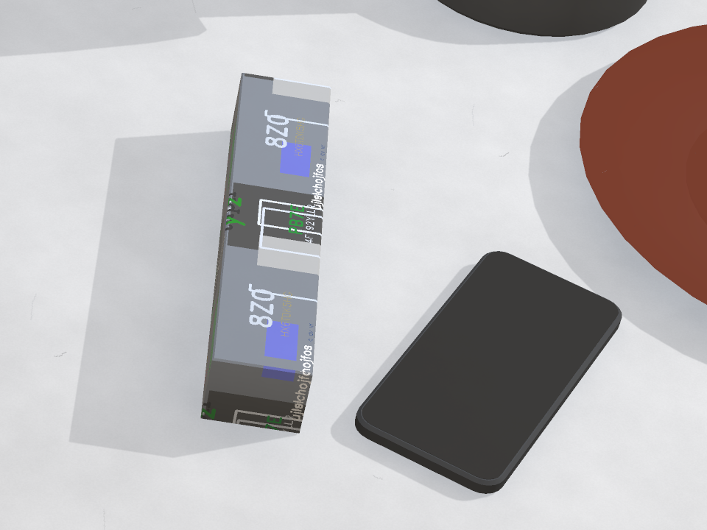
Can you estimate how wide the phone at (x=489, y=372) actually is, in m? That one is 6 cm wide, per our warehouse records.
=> 0.06 m
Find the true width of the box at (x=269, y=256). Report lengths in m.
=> 0.04 m
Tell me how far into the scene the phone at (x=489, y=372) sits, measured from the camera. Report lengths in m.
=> 1.06 m
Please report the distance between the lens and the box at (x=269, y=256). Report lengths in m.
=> 1.05 m
